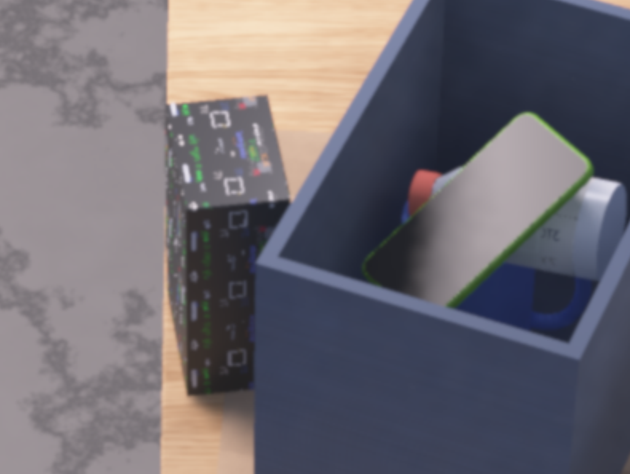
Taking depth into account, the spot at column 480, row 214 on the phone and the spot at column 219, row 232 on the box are 0.16 m apart.
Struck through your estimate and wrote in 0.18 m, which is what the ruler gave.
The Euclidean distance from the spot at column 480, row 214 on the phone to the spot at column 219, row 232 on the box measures 0.18 m.
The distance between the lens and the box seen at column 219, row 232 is 2.75 m.
